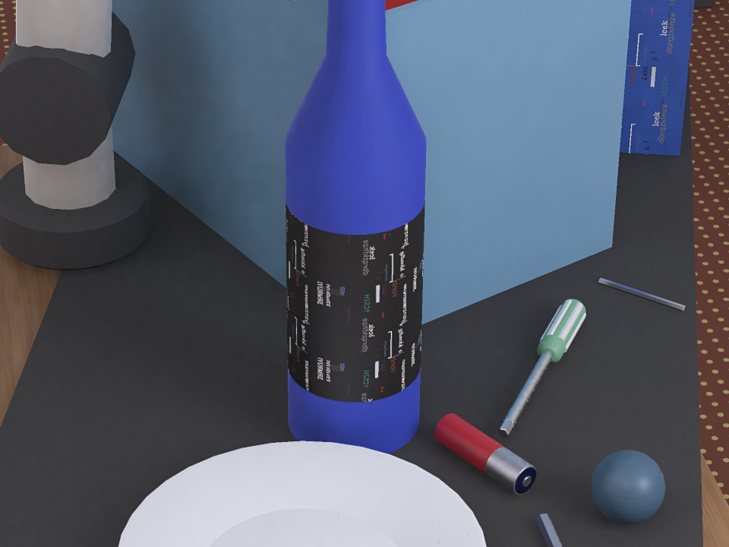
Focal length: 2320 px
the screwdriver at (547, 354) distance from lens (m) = 1.38
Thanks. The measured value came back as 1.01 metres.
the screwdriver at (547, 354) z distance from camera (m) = 1.01
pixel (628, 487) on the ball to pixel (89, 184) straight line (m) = 0.31
